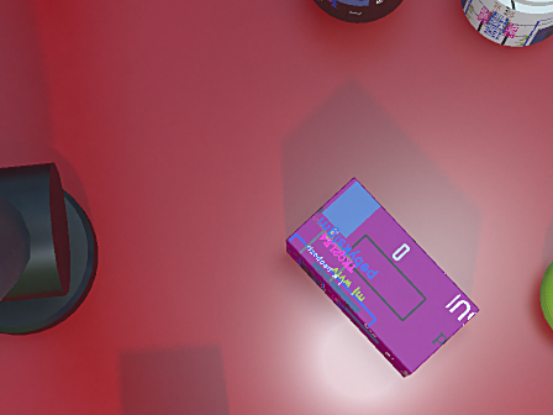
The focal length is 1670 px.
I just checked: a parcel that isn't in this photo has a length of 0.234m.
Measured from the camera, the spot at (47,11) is 1.237m away.
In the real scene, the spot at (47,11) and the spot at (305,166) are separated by 0.223m, point to point.
